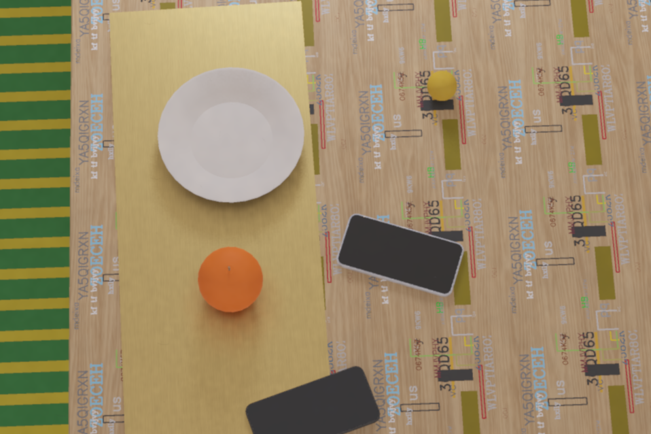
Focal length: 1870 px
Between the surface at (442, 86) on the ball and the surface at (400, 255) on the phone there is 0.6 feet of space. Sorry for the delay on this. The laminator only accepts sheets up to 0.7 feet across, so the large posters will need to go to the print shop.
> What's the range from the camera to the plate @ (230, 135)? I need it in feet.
6.3 feet.
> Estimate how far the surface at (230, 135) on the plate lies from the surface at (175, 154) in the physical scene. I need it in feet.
0.2 feet.
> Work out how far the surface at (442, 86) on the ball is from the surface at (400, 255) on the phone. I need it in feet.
0.6 feet.
